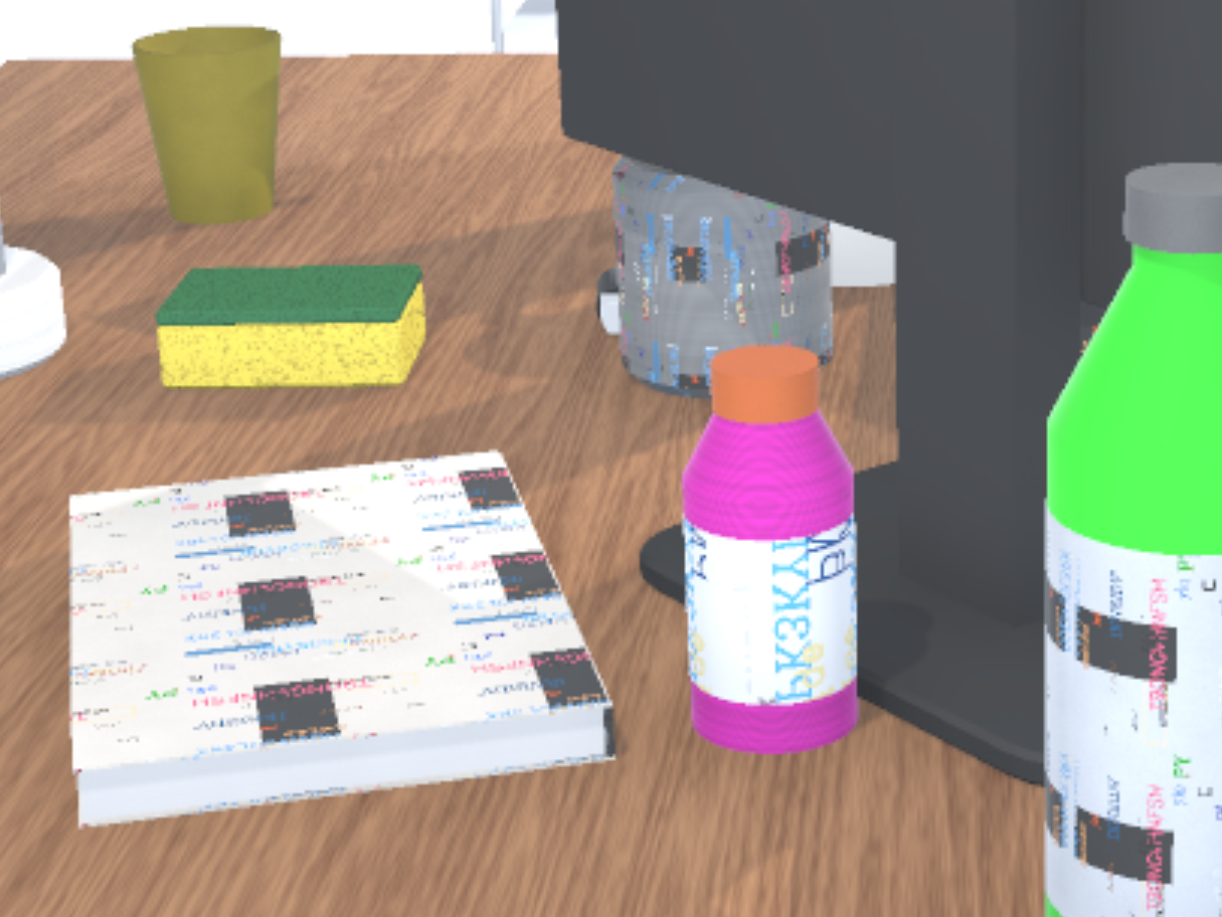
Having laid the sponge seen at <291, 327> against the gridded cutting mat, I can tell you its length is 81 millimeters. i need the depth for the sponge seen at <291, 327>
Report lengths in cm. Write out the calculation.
True size = 8.1 cm, as given
Edge pixels: (161, 327), (423, 327)
Size in pixels = 423 - 161 = 262 px
Focal length ≈ 2820 px
Distance = focal length * true size / size in pixels = 2820 * 8.1 / 262 = 87.2 cm
